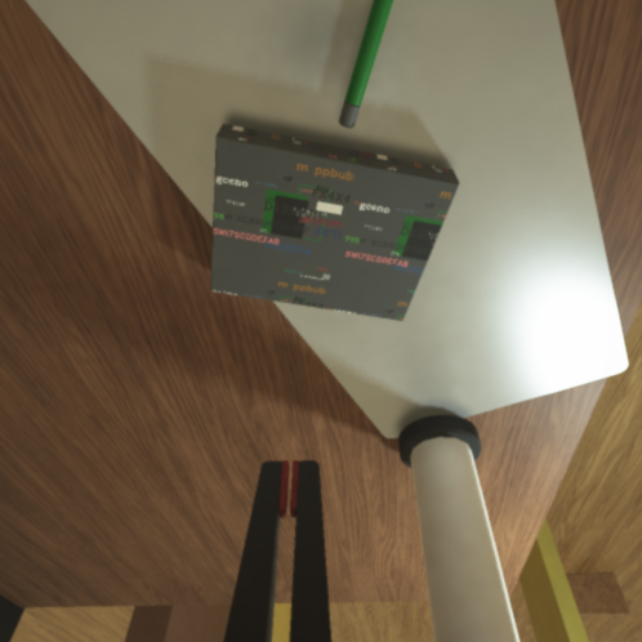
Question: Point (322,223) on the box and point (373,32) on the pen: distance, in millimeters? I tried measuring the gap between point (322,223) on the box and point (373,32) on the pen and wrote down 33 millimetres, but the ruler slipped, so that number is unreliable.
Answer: 117 millimetres

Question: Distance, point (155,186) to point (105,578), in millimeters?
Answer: 806 millimetres

